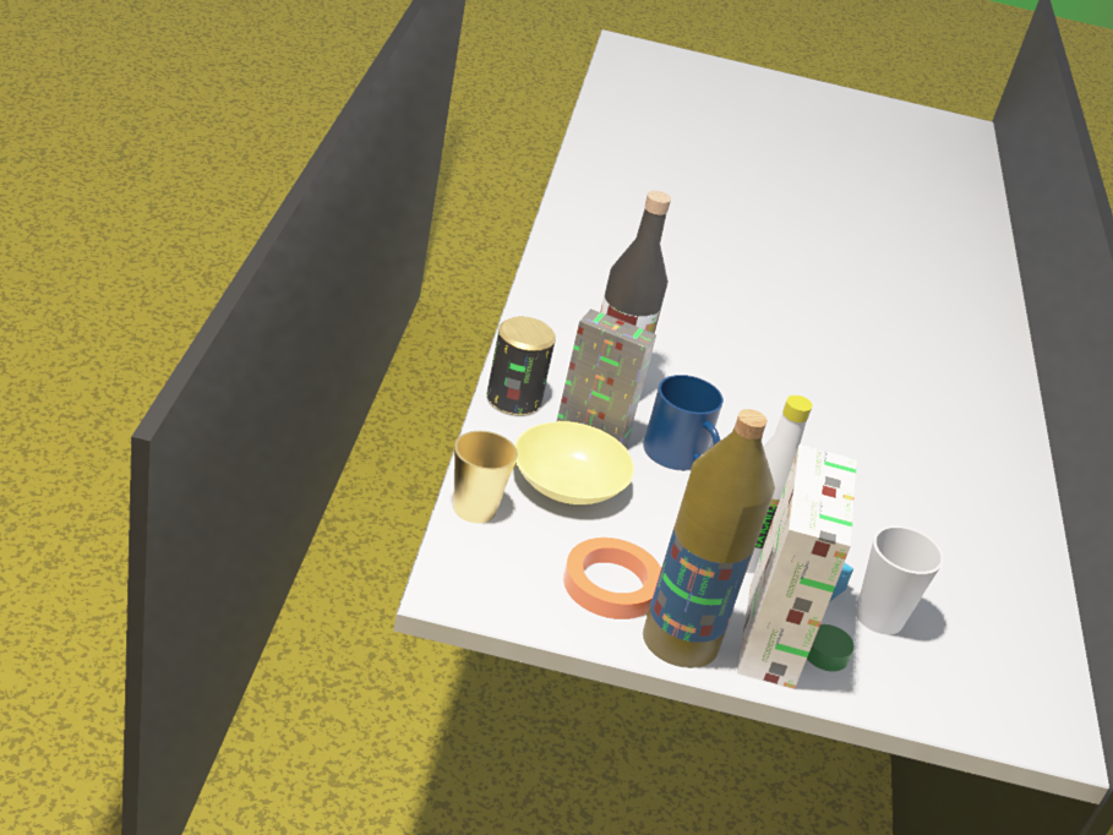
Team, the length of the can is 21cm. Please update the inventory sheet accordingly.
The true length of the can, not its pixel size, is 21cm.
